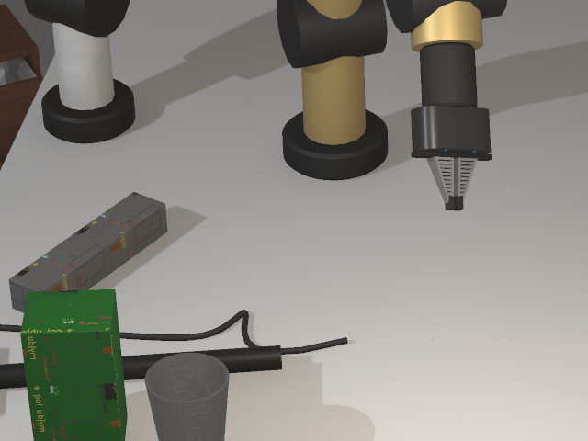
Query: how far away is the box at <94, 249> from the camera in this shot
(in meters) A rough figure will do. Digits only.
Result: 2.5
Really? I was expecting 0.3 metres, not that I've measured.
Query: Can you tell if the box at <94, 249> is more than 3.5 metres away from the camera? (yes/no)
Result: no
